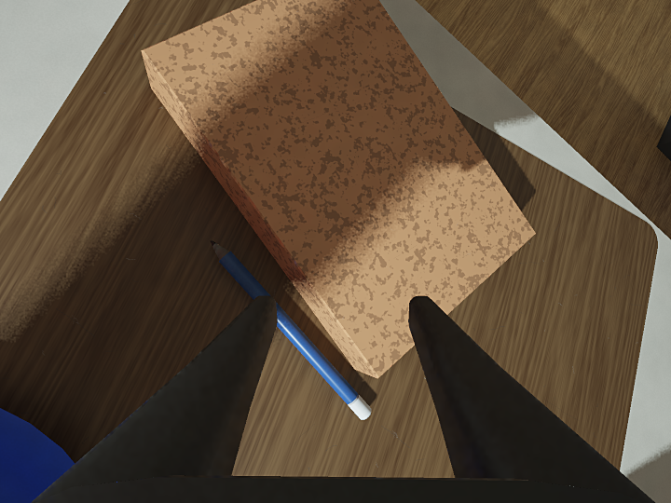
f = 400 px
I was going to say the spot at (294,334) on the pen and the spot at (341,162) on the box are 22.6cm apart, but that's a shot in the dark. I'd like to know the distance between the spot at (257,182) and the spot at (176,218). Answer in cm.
5.1 cm
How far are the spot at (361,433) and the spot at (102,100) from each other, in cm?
21.6 cm
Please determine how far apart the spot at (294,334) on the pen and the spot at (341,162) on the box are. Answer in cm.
8.9 cm
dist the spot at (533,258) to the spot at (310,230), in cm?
16.3 cm
